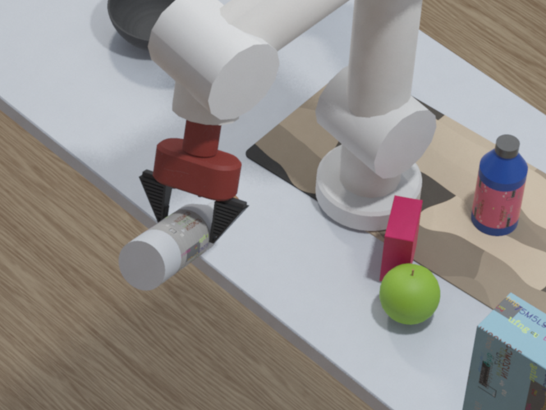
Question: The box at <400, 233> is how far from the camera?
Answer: Around 8.2 feet.

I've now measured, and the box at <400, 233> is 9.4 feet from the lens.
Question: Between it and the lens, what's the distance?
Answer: 9.4 feet.

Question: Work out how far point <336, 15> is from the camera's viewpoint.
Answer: Around 10.9 feet.

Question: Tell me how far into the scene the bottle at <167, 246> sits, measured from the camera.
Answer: Around 8.8 feet.

